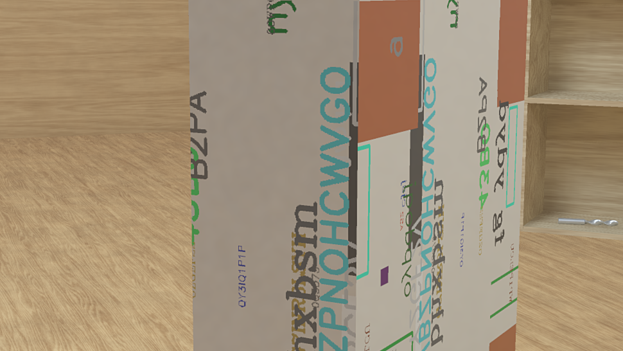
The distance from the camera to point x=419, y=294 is 26 cm.
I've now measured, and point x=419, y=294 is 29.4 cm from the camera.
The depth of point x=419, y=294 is 29.4 cm.
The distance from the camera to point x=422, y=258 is 29.4 cm.
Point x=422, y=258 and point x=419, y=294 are 0.9 cm apart.
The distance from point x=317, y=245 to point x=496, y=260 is 9.4 cm.
